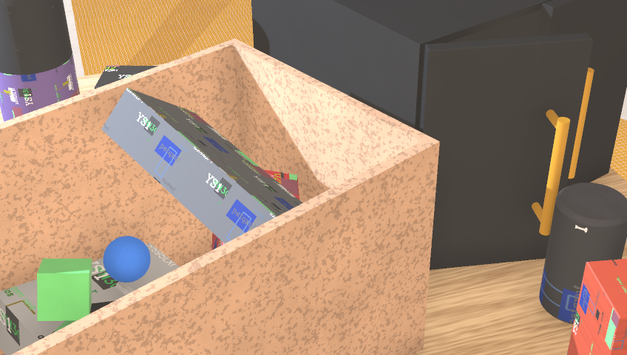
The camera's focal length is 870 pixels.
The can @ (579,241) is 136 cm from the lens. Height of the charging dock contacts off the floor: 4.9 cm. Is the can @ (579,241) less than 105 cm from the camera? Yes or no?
no

